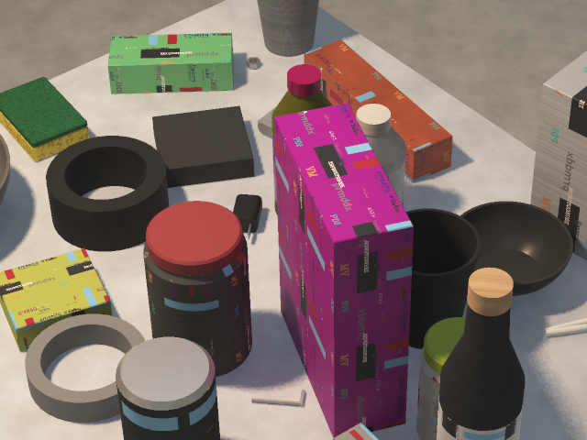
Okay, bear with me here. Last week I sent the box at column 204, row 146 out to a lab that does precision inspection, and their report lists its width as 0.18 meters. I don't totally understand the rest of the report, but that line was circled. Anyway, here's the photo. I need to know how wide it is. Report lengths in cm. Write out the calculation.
Actual span = 18.0 cm (your figure)
There's nothing to calculate: the width is 18.0 cm.
